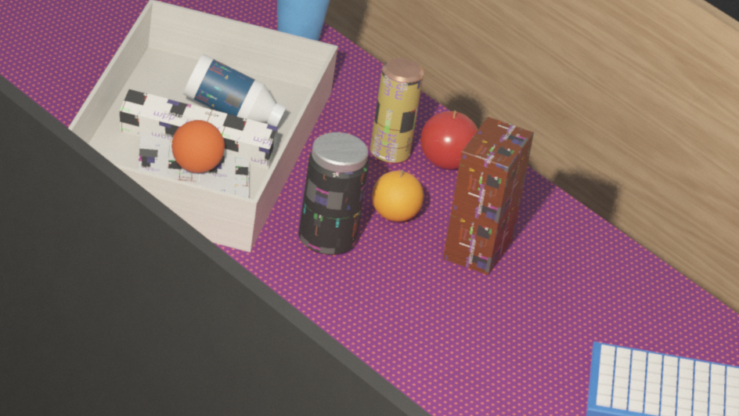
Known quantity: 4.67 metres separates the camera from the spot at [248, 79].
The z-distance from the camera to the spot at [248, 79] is 4.67 metres.
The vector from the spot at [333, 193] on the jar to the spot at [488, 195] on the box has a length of 0.23 metres.
